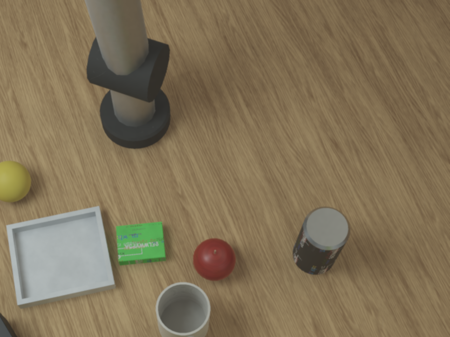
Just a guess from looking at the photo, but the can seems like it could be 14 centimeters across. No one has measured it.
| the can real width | 6.3 centimeters. |
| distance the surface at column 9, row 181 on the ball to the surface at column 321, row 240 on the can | 48 centimeters. |
